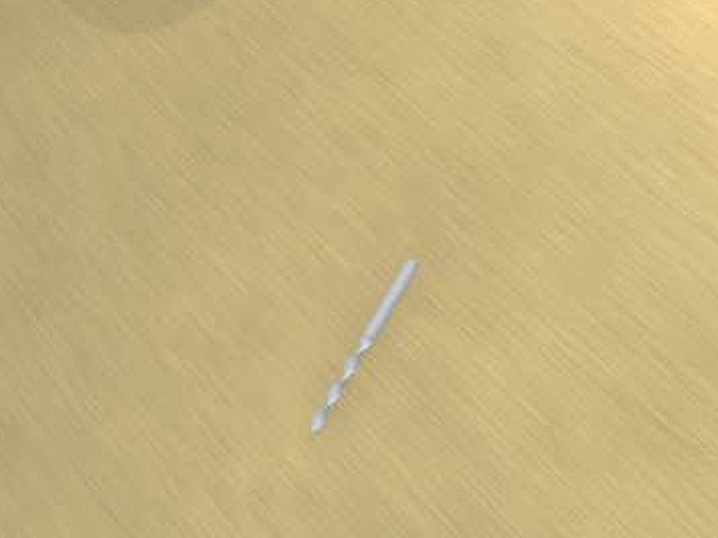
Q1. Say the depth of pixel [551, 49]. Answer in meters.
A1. 0.215

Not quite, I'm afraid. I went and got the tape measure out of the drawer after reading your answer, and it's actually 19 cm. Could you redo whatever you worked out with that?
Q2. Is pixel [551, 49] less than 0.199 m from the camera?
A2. yes

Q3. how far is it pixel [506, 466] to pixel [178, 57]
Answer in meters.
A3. 0.127

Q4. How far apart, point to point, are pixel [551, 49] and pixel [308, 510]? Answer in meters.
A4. 0.111

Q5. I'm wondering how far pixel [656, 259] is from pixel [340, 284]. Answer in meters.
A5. 0.066

